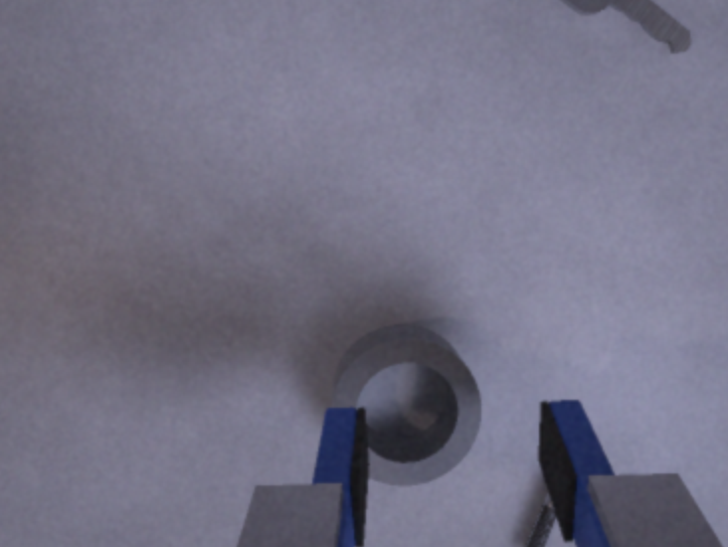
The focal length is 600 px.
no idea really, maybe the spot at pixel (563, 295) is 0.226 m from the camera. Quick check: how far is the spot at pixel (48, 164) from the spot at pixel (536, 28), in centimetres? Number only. 16.2
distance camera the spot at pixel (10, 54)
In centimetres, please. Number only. 18.5
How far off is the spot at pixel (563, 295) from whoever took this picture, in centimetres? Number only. 20.4
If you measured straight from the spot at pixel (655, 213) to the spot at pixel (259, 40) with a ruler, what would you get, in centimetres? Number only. 14.4
